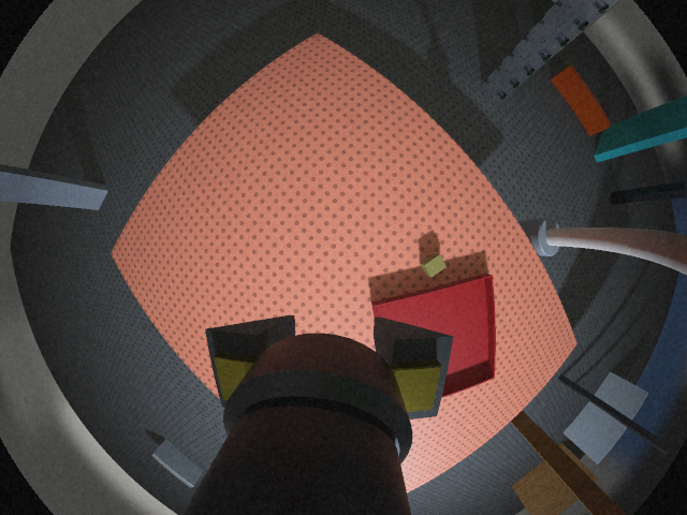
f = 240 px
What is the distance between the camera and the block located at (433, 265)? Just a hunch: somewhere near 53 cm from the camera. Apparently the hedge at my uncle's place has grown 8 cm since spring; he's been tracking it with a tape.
40.5 cm
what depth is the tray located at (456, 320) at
43.7 cm
